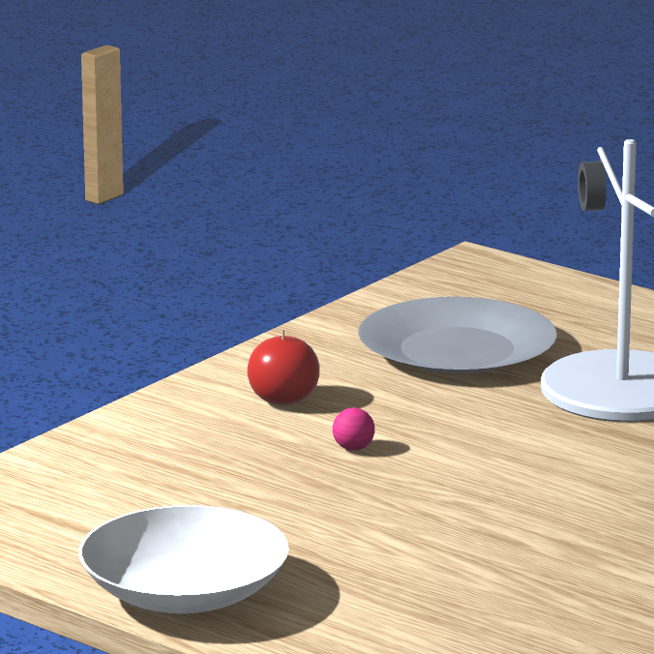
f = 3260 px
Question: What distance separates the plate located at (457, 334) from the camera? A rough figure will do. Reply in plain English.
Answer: Depth: 3.3 m.

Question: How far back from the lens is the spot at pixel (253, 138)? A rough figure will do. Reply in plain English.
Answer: 6.3 m.

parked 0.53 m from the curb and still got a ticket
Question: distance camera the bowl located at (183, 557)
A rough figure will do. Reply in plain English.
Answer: The camera is 2.8 m from the bowl located at (183, 557).

